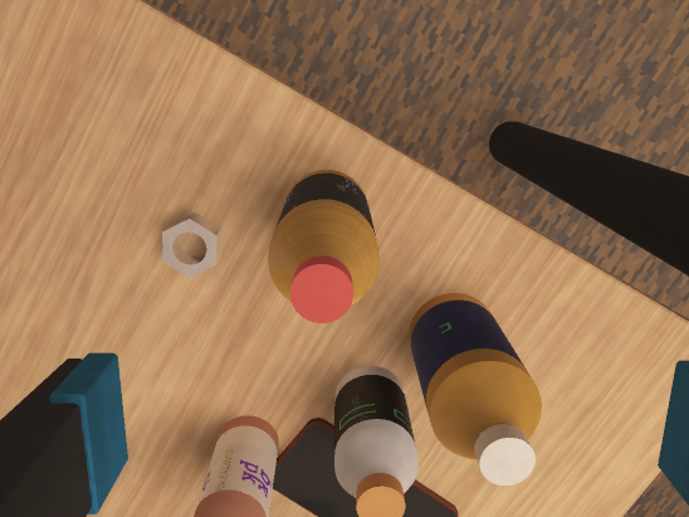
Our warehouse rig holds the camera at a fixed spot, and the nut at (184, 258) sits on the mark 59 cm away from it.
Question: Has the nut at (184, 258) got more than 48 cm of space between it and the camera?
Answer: yes

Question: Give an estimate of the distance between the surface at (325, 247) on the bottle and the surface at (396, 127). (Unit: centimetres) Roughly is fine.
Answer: 130 cm

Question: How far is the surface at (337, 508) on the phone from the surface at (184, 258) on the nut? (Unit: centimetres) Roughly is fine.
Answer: 32 cm

